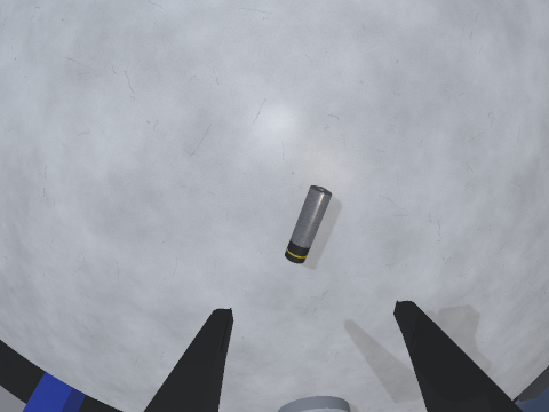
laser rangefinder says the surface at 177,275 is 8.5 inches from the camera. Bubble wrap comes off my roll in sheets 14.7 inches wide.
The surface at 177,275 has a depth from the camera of 8.5 inches.
